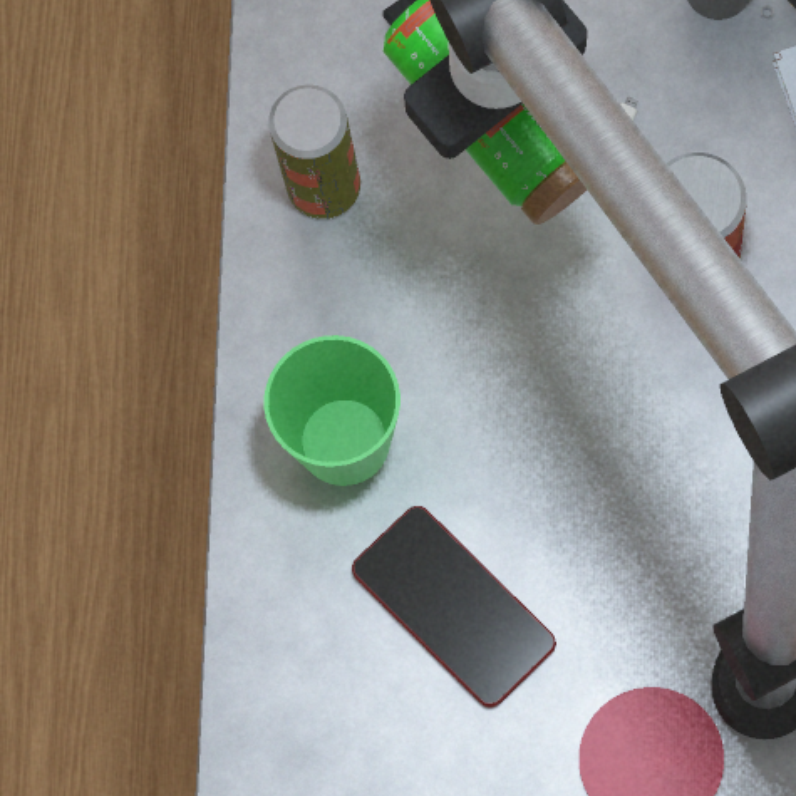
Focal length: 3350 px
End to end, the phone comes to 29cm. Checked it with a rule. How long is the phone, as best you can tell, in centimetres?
29cm
